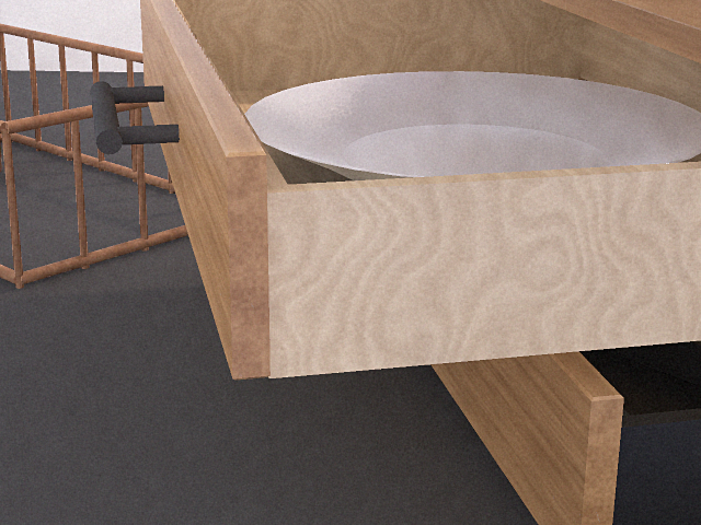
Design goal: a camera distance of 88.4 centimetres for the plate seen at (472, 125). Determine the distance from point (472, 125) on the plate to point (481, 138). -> 3 centimetres
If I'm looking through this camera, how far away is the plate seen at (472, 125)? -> 68.8 centimetres
